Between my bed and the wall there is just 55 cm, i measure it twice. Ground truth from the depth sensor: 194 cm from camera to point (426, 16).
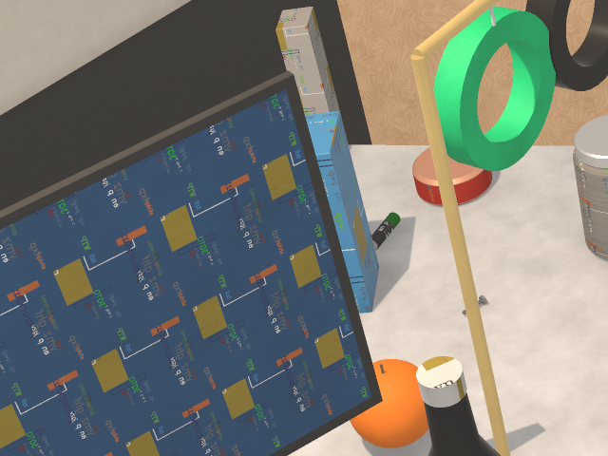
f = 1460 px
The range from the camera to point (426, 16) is 194 cm.
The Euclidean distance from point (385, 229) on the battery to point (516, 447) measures 36 cm.
